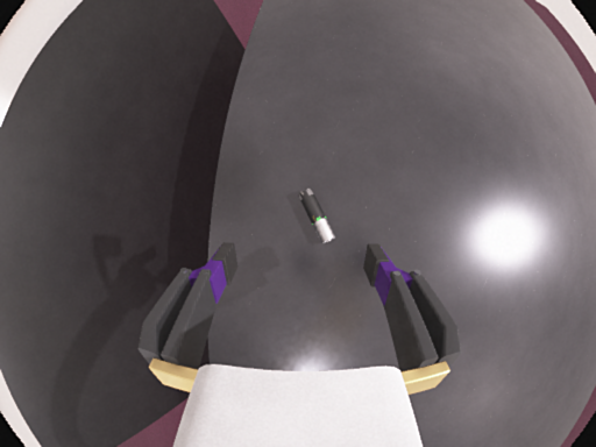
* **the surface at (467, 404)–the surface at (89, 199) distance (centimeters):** 82.6
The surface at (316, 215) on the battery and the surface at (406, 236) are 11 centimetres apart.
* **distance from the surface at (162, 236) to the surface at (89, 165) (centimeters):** 31.7
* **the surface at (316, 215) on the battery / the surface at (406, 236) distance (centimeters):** 11
